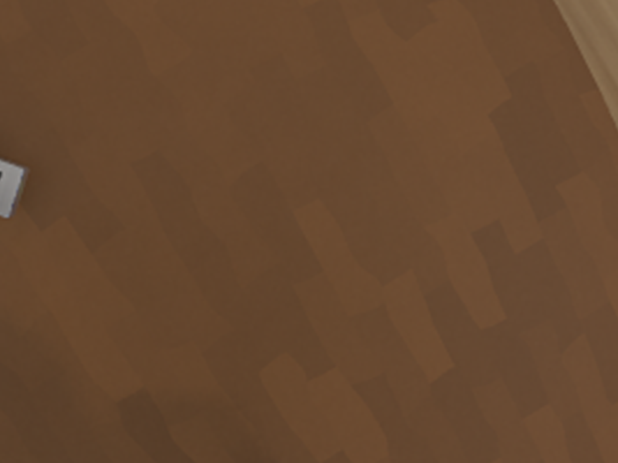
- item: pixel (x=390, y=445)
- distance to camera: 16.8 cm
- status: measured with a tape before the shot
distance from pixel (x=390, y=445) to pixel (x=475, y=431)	2.3 cm
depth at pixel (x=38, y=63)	14.6 cm
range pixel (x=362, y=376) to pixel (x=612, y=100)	9.5 cm
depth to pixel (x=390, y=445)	16.8 cm
